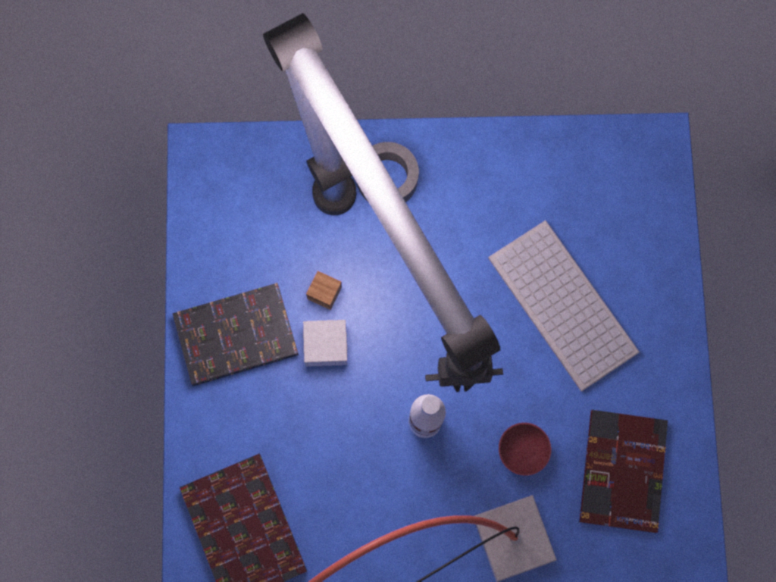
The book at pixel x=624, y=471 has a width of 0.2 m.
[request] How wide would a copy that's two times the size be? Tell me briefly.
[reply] That comes to 0.4 m.
